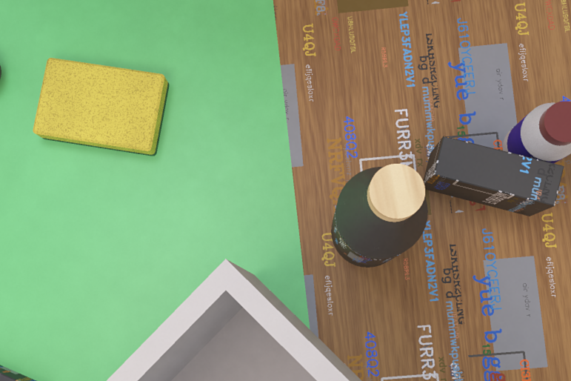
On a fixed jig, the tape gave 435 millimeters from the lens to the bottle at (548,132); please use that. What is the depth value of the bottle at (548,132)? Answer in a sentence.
The depth is 435 millimeters.

